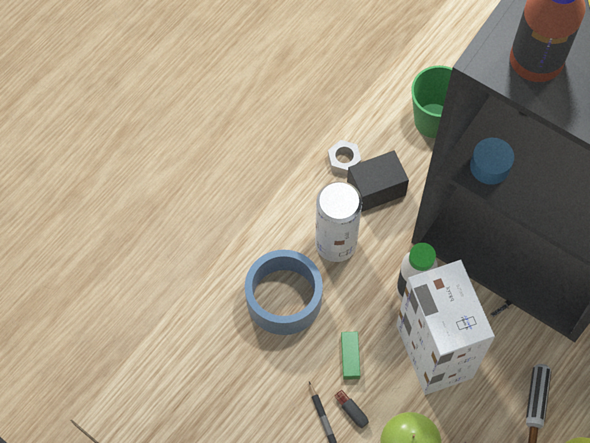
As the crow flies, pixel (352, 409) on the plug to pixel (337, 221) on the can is 23 cm.
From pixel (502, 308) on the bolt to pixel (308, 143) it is 107 cm.
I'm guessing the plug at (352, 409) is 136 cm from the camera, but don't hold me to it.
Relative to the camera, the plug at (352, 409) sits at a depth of 133 cm.
